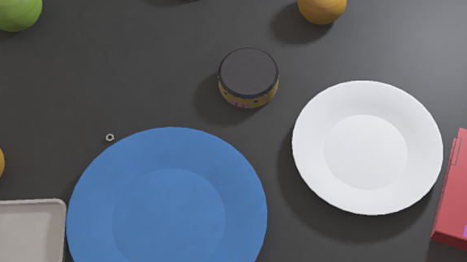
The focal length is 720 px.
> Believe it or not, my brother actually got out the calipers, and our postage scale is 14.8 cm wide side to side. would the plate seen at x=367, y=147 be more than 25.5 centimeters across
no
